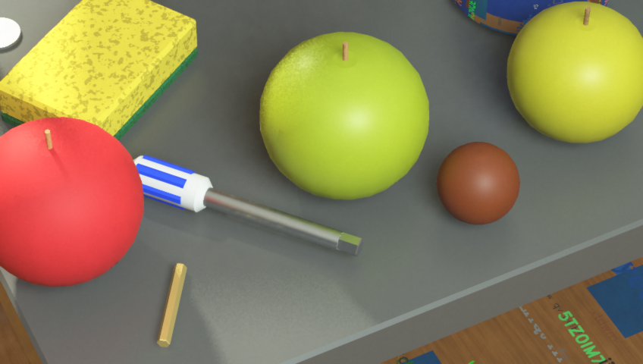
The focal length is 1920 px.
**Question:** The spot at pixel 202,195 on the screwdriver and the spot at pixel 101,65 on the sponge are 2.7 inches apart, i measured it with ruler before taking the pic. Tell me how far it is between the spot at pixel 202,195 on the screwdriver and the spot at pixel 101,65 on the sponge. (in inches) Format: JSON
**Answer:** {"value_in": 2.7}

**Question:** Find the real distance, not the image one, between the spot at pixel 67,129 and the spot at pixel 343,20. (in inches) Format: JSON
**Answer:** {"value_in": 6}

